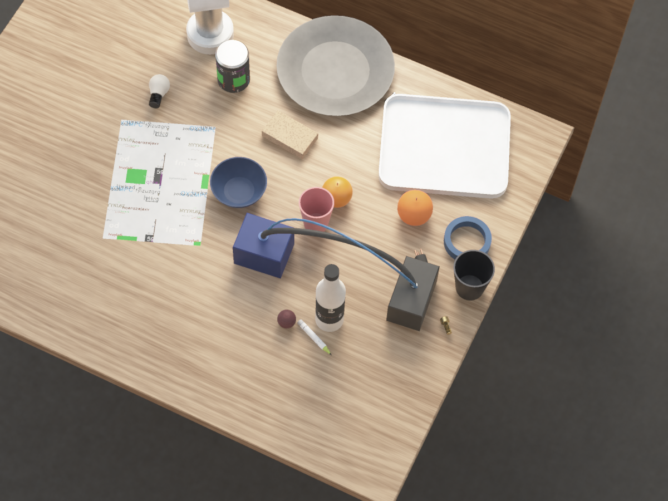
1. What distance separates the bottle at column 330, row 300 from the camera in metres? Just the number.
3.19
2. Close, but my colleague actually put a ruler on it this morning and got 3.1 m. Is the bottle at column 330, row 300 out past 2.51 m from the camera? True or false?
true
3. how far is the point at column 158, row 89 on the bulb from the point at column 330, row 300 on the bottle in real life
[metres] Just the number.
0.67
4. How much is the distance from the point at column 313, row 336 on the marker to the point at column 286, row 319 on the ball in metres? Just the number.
0.07
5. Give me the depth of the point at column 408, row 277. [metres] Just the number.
3.18
